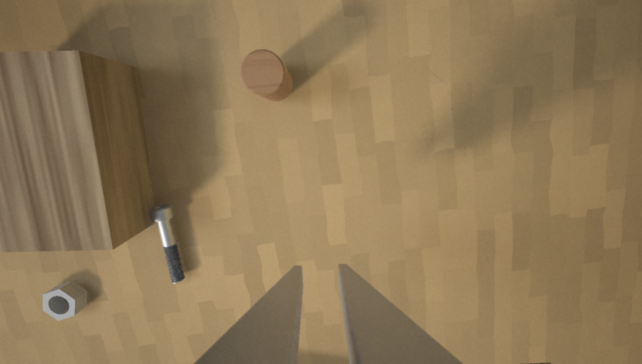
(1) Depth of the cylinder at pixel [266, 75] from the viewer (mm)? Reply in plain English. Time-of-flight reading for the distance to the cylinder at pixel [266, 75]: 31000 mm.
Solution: 31000 mm can't be right. It looks like about 129 mm.
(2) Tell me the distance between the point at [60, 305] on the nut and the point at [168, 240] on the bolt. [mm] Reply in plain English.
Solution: It comes to 89 mm.
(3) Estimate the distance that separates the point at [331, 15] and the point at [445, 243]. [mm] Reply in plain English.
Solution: Just about 150 mm.
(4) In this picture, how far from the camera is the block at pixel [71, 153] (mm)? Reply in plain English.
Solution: Estimated at 134 mm.
